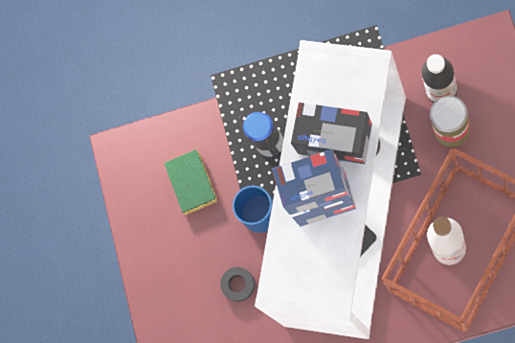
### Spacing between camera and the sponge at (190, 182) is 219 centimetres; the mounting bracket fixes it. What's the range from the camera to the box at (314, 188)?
The box at (314, 188) sits 179 centimetres from the camera.

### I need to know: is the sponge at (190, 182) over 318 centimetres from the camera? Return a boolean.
false

